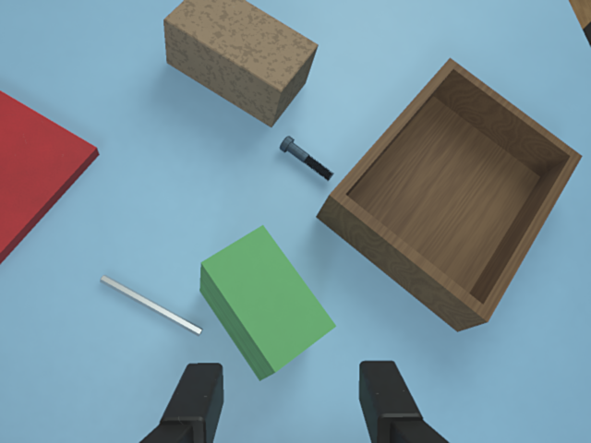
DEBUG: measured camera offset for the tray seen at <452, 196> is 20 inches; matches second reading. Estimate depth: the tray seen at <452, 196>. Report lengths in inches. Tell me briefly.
Depth: 20 inches.
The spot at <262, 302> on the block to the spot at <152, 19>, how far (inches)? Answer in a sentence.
It comes to 14.4 inches.
